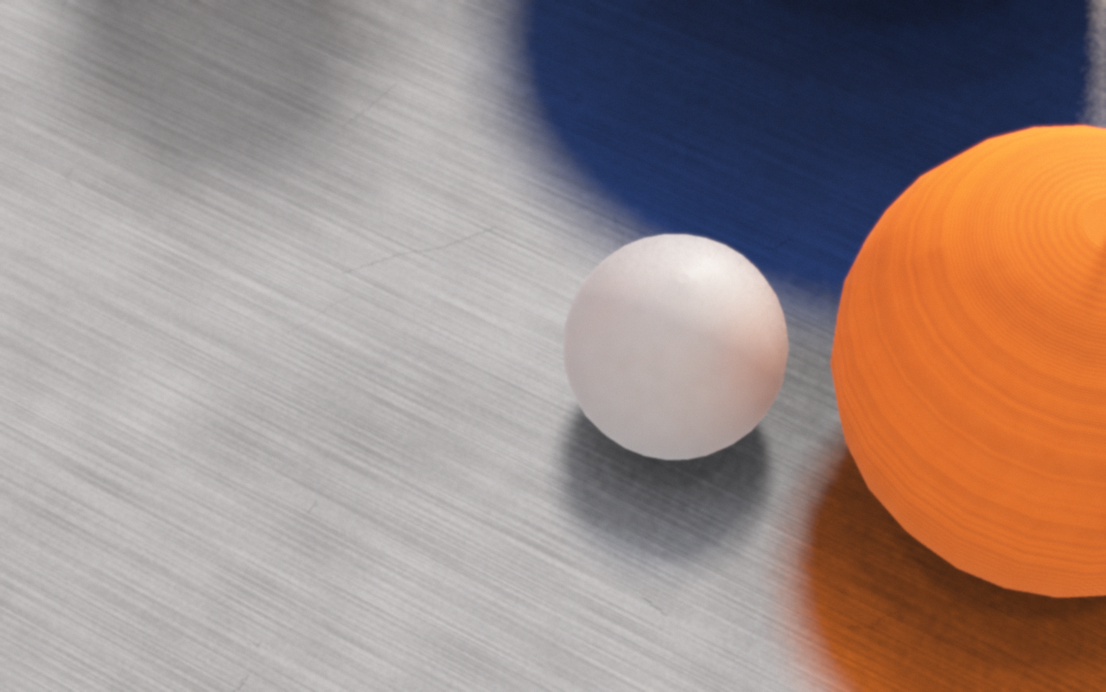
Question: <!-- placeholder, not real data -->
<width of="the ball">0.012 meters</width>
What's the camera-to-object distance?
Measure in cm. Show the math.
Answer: Actual size: about 3.9 cm
Endpoints: (563, 346), (788, 346)
Size in the image = 788 - 563 = 225 px
Focal length: about 2230 px
Depth = focal length * actual size / size in the image = 2230 * 3.9 / 225 = 38.7 cm
